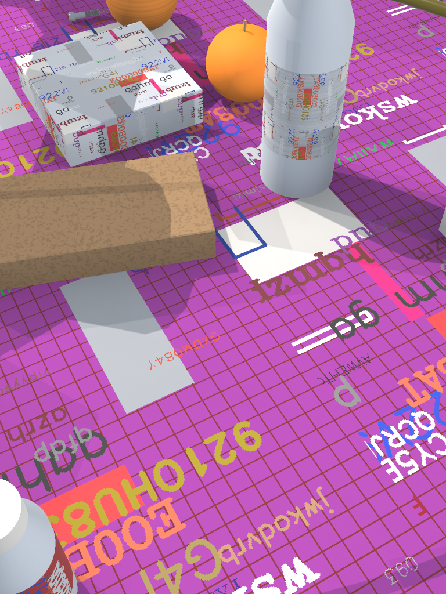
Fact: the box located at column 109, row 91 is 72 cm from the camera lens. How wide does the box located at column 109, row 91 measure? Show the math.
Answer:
Depth = 72.0 cm (from the question)
Opposite edges: (37, 114), (180, 65)
Size in the image = √((180 - 37)² + (114 - 65)²) = 151 px
Focal length ≈ 730 px
True size = depth × size in the image / focal length = 72.0 × 151 / 730 = 14.9 cm
